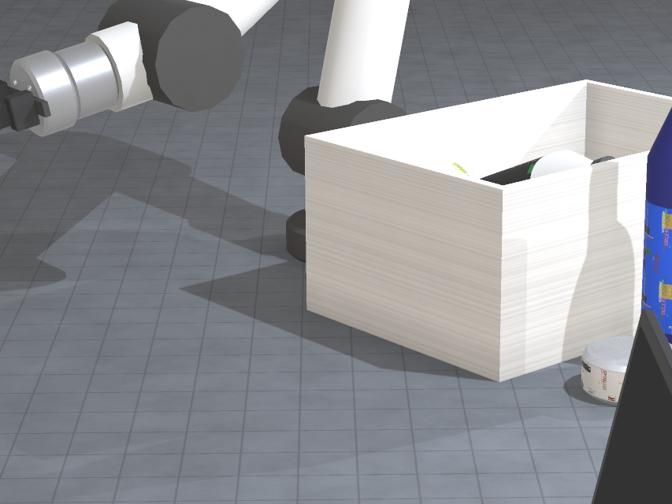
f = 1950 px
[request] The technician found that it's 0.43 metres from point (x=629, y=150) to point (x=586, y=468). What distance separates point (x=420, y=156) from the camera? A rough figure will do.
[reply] About 1.38 metres.
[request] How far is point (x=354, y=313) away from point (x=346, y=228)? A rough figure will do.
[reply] About 0.06 metres.
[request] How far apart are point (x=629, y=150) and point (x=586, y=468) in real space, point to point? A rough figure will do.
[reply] 0.43 metres.
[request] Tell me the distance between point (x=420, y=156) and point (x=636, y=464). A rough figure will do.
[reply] About 0.55 metres.
